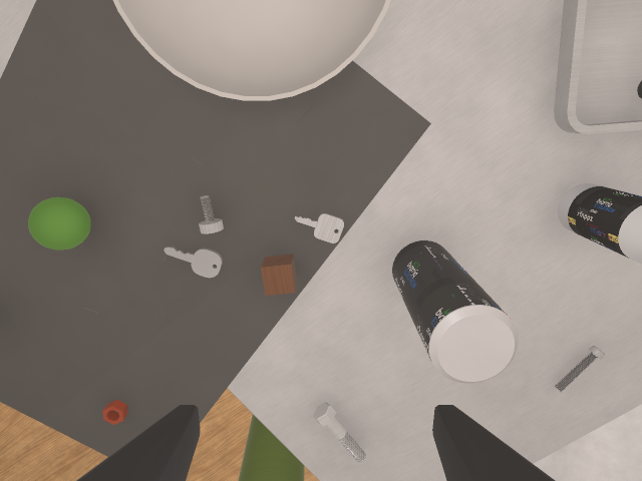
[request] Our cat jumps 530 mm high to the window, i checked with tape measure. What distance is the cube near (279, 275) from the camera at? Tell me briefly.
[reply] 339 mm from the camera.
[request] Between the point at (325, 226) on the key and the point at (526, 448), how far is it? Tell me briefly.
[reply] It's about 323 mm.
